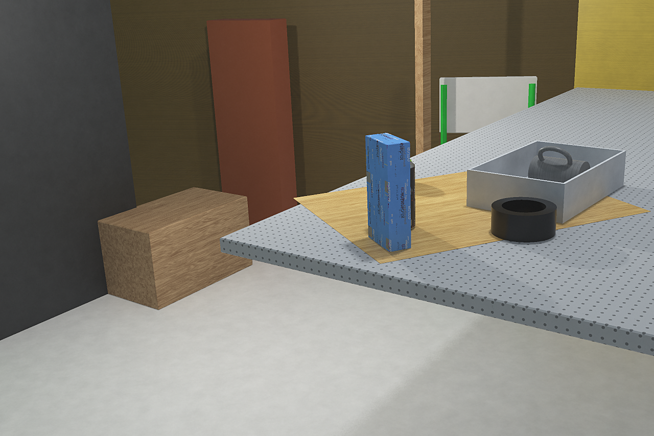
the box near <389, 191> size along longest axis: 0.2 m
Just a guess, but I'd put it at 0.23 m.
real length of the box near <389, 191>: 0.2 m
